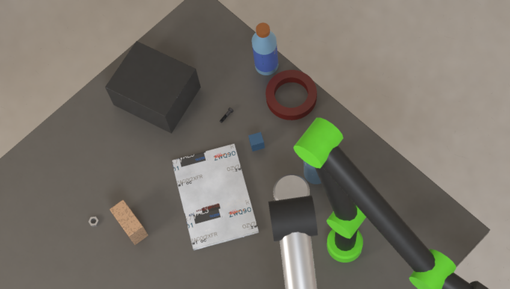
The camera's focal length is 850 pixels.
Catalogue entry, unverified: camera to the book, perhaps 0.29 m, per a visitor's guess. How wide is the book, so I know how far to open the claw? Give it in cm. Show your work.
Distance ≈ 181.6 cm
Edge pixels: (183, 205), (246, 188)
Size in pixels = √((246 − 183)² + (205 − 188)²) = 65 px
Actual size = distance × size in pixels ÷ focal length = 181.6 × 65 ÷ 850 = 13.9 cm
